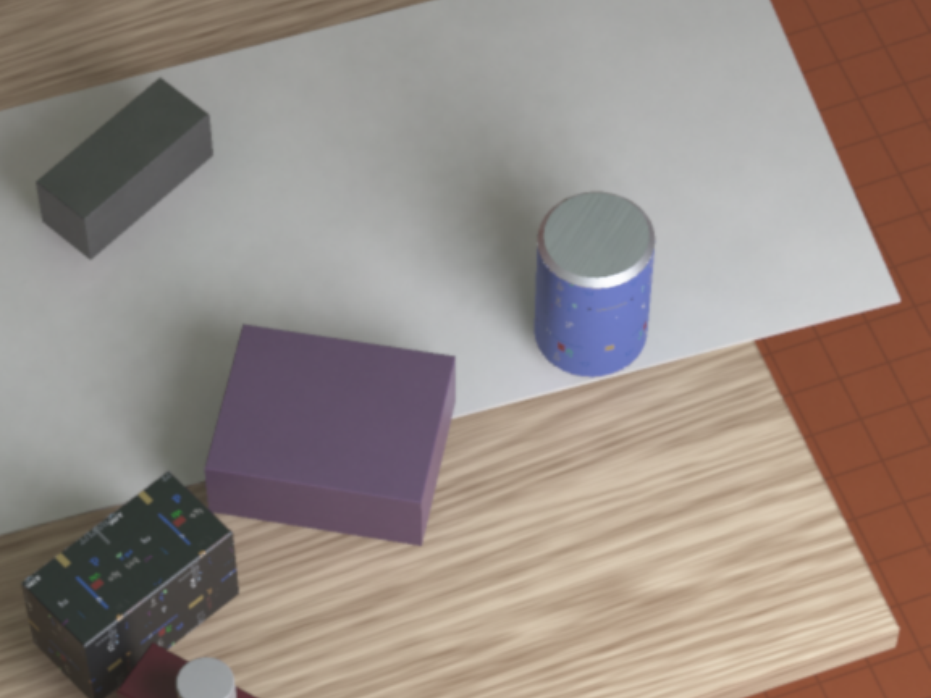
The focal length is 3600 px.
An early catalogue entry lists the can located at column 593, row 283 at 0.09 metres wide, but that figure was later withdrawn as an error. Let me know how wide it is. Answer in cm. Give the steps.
Distance ≈ 228.6 cm
Endpoints: (537, 283), (650, 287)
Size in the image = √((650 - 537)² + (287 - 283)²) = 113 px
Physical size = distance · size in the image / focal length = 228.6 · 113 / 3600 = 7.2 cm
